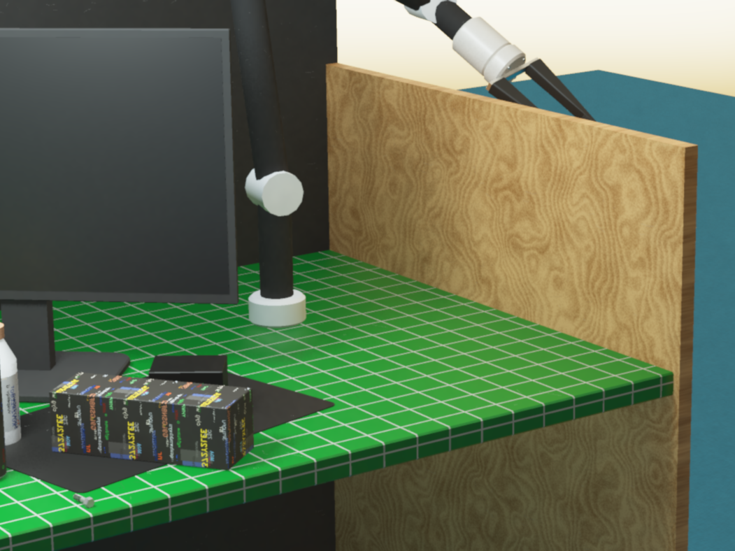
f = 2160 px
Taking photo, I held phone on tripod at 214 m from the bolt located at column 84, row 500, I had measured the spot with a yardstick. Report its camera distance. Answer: 214 m can't be right. It looks like about 214 centimeters.
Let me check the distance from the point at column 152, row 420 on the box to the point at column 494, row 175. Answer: 70 centimeters
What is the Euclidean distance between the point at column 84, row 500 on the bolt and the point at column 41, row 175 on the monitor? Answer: 48 centimeters
